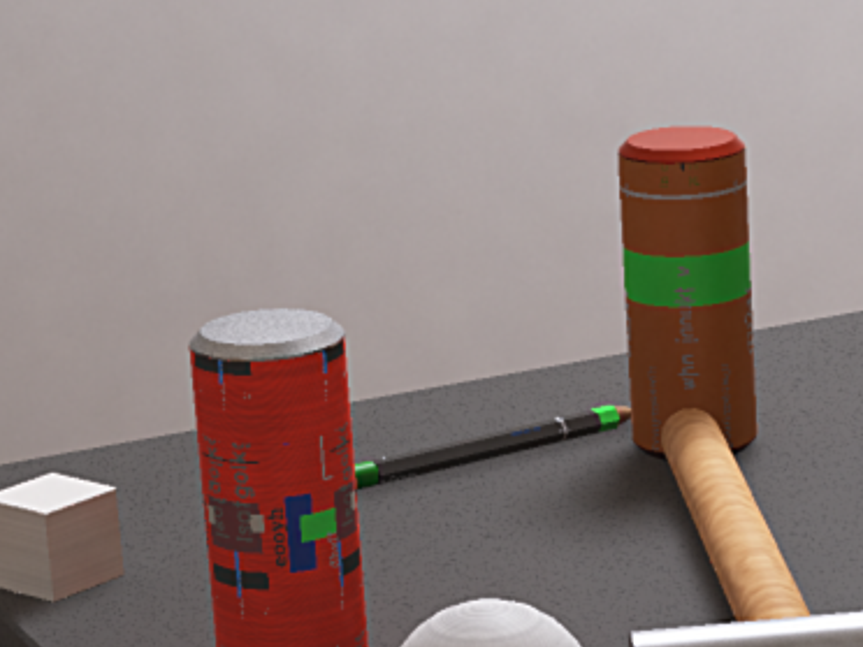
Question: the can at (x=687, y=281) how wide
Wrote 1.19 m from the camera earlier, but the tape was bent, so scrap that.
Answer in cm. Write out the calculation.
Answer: Depth ~ 150.6 cm
Endpoints: (624, 295), (749, 289)
Size in pixels = sqrt((749 - 624)**2 + (295 - 289)**2) = 125 px
Focal length ~ 3620 px
Real size = depth * size in pixels / focal length = 150.6 * 125 / 3620 = 5.2 cm
